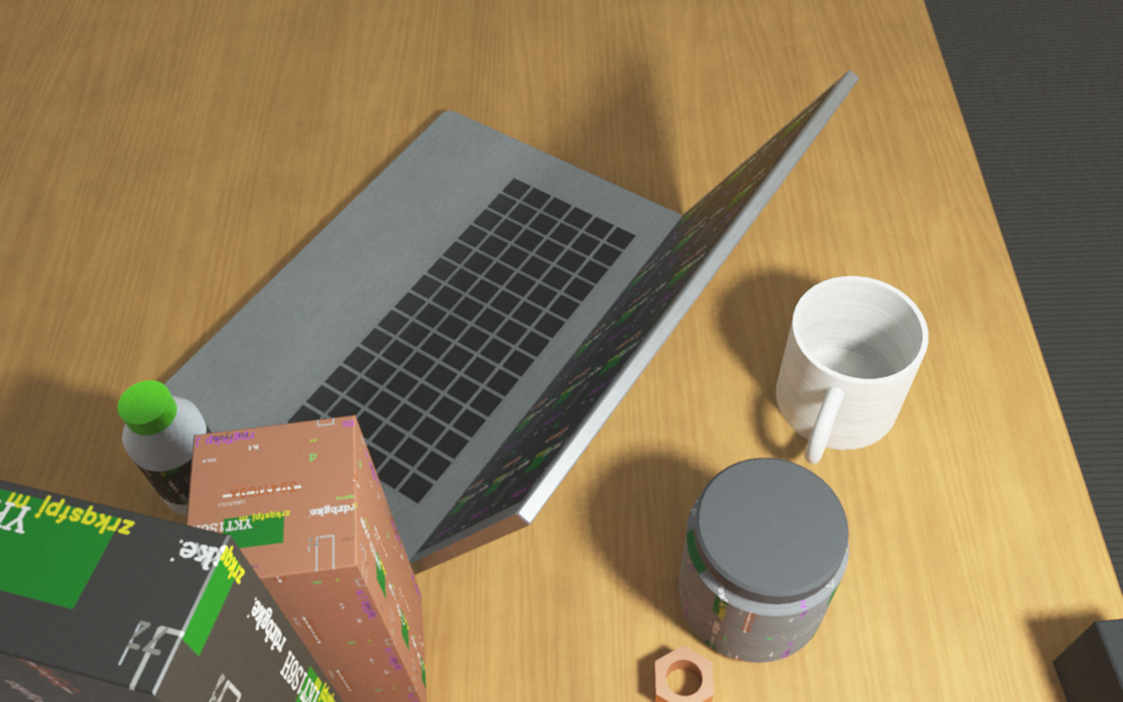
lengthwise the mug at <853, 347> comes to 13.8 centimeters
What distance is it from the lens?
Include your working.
Physical span ≈ 13.8 cm (given)
Edges: (831, 448), (873, 279)
Span in pixels = sqrt((873 - 831)^2 + (448 - 279)^2) = 174 px
Focal length ≈ 1060 px
Depth = focal length * physical span / span in pixels = 1060 * 13.8 / 174 = 84.1 cm
